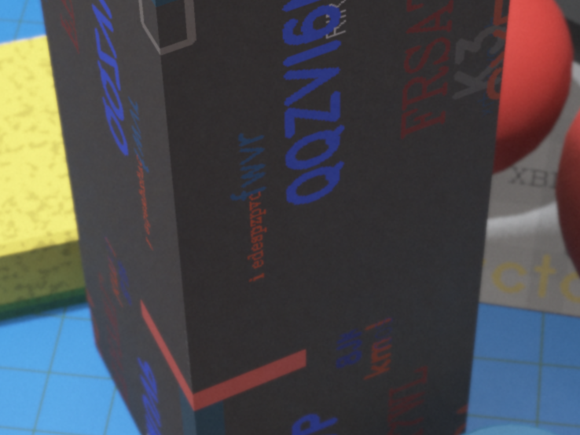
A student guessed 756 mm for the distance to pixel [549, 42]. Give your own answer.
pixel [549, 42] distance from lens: 485 mm
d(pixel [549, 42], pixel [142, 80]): 181 mm
